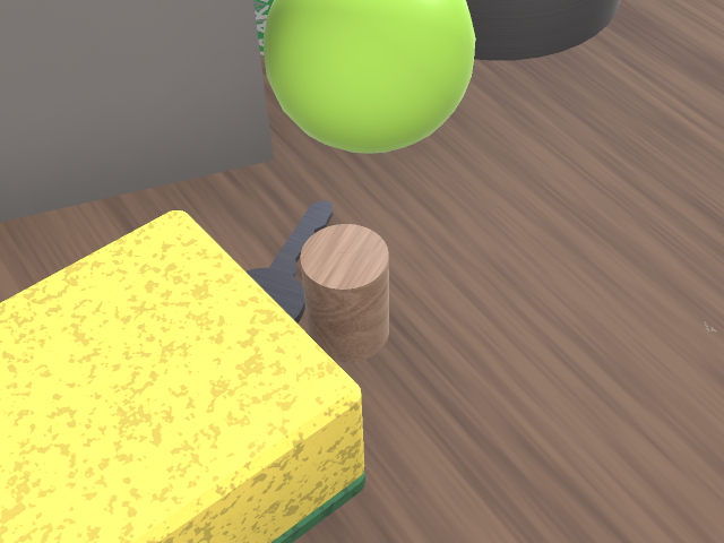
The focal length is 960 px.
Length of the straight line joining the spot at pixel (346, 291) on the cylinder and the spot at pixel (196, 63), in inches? approx. 3.4 inches
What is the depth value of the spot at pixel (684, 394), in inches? approx. 9.6 inches
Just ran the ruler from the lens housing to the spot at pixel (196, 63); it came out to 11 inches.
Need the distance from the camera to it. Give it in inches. 11 inches
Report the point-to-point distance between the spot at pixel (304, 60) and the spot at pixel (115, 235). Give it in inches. approx. 3.1 inches
